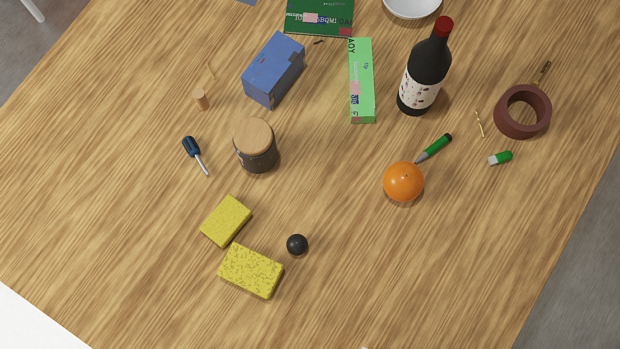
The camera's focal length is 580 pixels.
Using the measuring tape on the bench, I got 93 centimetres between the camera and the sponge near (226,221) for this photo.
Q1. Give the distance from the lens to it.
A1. That's given as 93 centimetres.

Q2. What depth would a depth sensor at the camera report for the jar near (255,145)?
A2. The depth is 89 centimetres.

